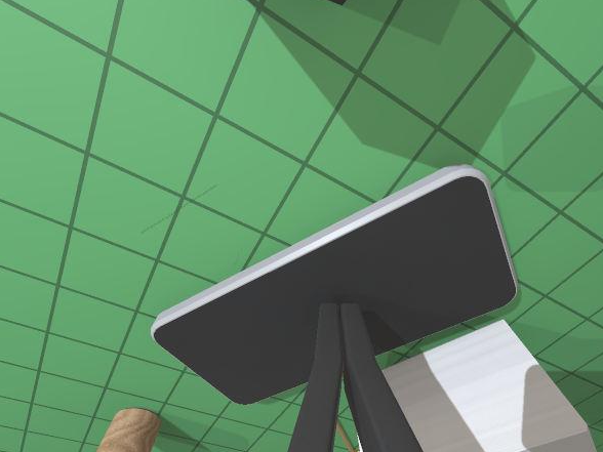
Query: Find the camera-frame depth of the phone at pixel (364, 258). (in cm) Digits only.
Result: 10.5
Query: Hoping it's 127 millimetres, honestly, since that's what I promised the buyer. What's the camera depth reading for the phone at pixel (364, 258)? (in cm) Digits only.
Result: 10.5
